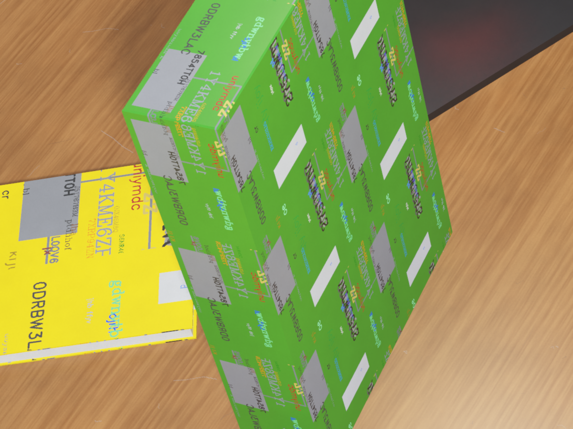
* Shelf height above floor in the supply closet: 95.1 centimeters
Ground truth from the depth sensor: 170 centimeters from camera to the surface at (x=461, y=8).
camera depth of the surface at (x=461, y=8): 170 centimeters.
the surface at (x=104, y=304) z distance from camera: 154.8 centimeters.
